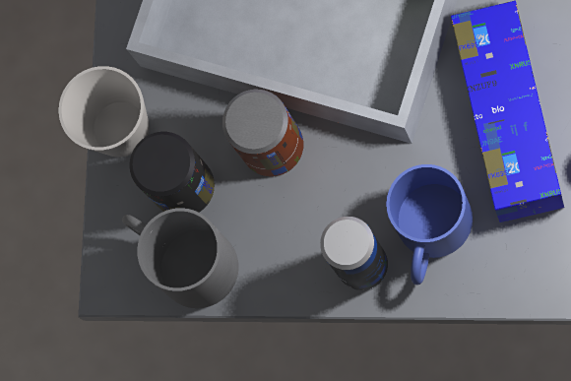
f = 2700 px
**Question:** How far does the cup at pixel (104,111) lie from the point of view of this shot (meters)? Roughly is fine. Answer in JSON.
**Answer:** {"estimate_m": 2.8}

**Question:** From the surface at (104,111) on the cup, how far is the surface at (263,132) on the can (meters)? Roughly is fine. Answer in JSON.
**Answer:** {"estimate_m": 0.2}

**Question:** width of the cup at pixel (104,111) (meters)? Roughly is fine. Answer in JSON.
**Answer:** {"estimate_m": 0.1}

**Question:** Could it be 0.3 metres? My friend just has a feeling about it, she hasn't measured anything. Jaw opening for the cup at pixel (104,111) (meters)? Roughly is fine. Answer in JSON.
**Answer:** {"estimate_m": 0.1}

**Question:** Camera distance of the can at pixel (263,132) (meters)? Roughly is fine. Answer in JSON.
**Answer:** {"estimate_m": 2.7}

